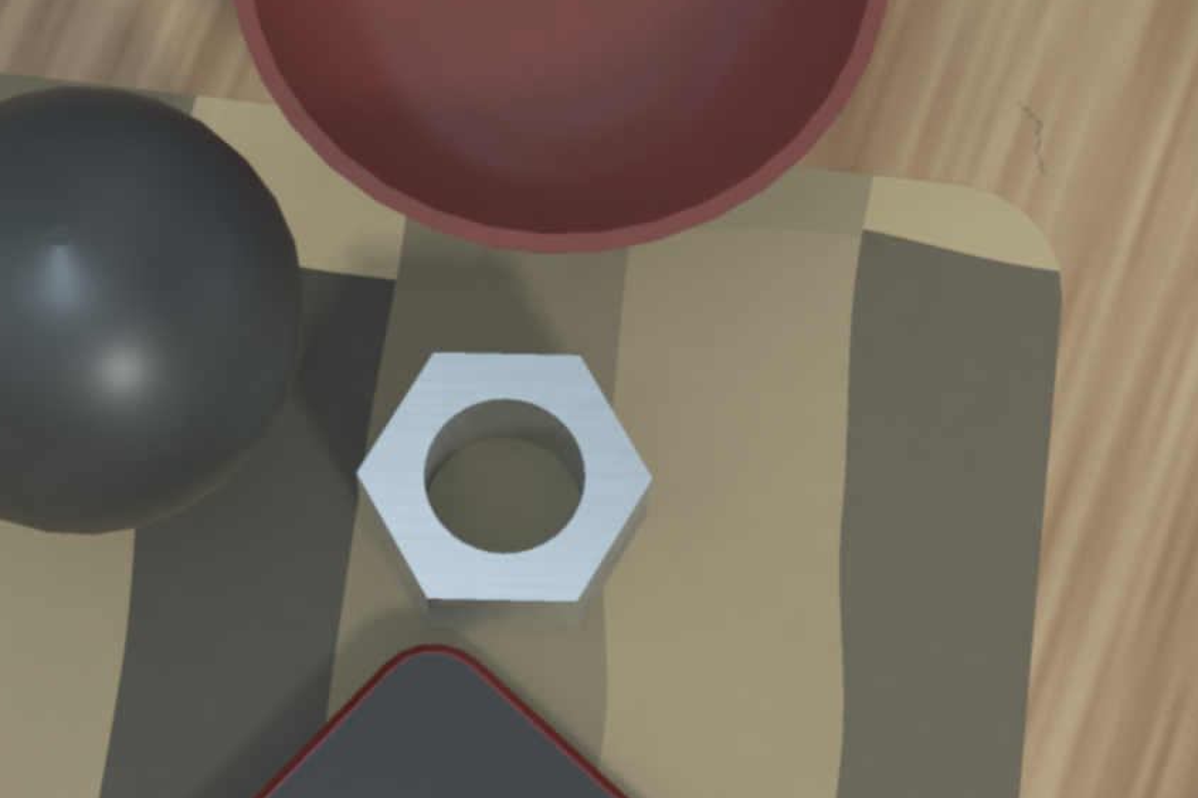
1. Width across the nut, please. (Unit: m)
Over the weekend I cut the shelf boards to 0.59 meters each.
In reality, the nut is 0.043 meters wide.
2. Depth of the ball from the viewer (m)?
The z-distance from the camera to the ball is 0.571 meters.
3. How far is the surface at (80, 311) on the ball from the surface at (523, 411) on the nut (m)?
In the real scene, the surface at (80, 311) on the ball and the surface at (523, 411) on the nut are separated by 0.08 meters, point to point.
